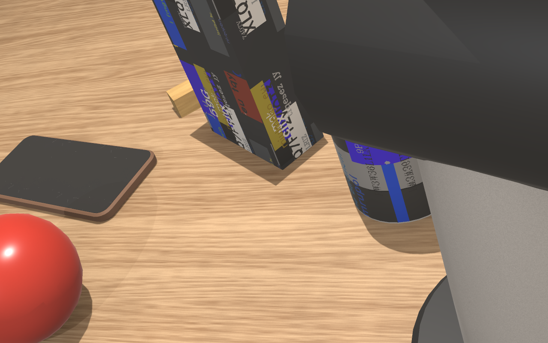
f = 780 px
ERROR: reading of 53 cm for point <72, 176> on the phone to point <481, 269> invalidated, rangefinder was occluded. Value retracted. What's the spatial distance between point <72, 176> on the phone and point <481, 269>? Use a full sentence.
A straight line from point <72, 176> on the phone to point <481, 269> would be 38.8 cm long.

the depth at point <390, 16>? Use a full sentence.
Along the camera's viewing axis, point <390, 16> is 21.3 cm out.

